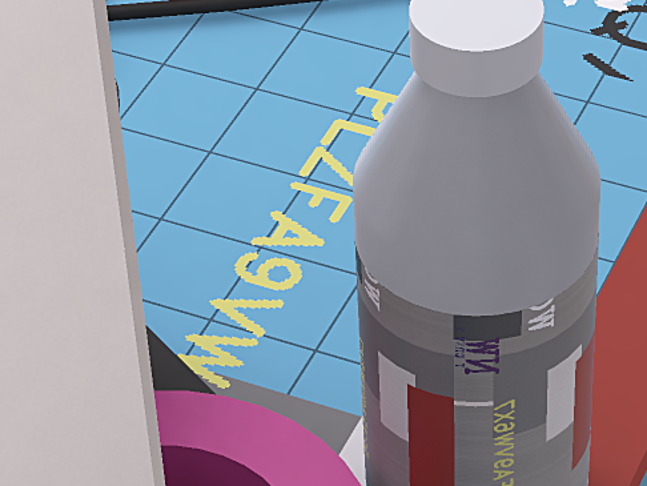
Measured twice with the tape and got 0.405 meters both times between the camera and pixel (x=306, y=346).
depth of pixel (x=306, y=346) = 0.405 meters
